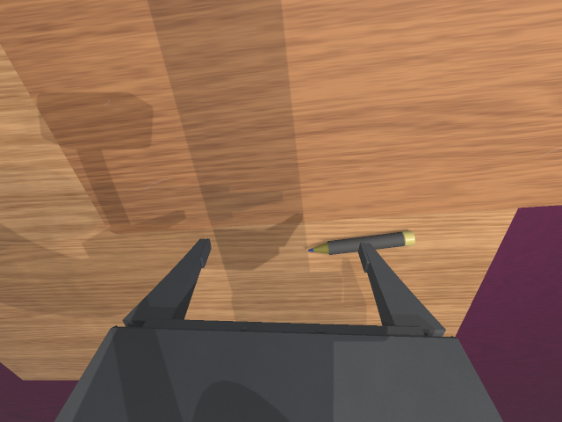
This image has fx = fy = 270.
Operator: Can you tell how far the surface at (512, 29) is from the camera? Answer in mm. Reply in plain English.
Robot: Depth: 179 mm.
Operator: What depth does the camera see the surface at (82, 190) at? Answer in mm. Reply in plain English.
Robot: Close to 261 mm.
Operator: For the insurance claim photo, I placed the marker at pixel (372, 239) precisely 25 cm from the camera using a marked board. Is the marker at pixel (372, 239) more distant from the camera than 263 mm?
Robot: no
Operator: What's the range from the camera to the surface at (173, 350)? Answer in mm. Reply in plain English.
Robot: 101 mm from the camera.
